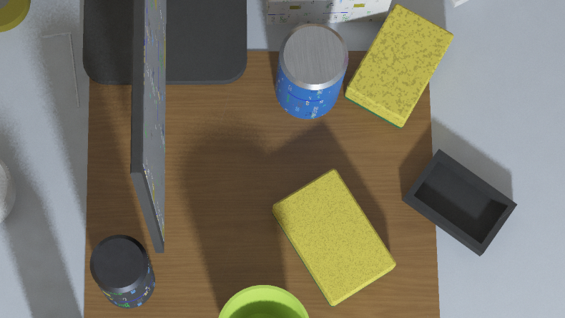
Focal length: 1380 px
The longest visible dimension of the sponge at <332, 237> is 0.4 ft.
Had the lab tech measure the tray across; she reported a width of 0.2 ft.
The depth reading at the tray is 4.3 ft.
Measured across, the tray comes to 0.2 ft.
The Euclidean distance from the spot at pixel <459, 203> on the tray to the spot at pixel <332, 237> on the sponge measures 0.4 ft.
